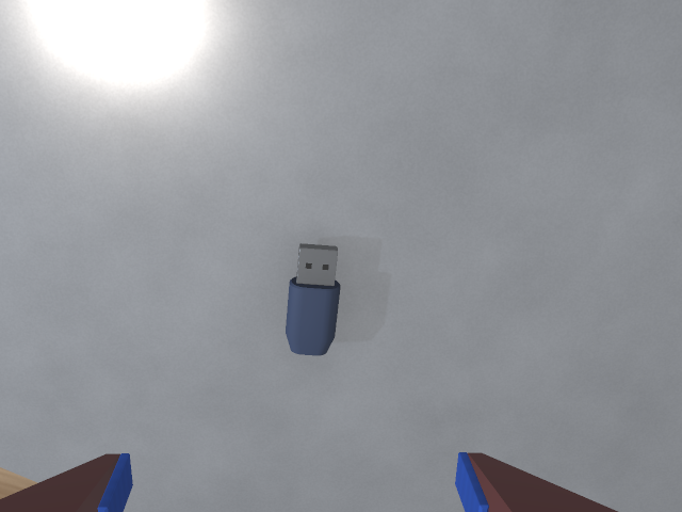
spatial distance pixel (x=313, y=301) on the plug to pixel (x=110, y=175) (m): 0.073
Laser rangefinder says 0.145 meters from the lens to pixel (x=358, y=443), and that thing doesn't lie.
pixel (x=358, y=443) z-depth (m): 0.145
